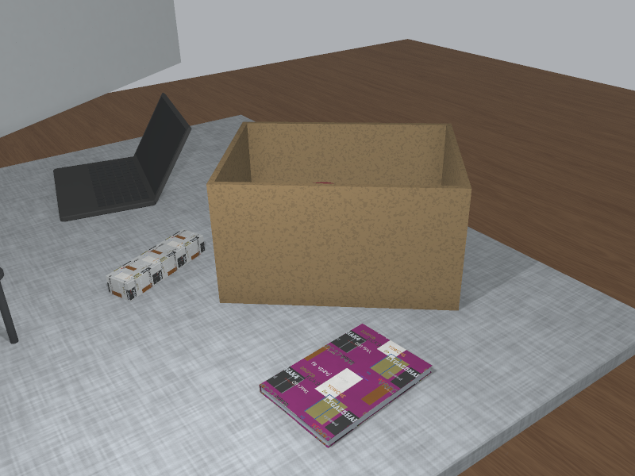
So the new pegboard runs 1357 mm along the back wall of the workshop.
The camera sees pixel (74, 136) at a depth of 4343 mm.
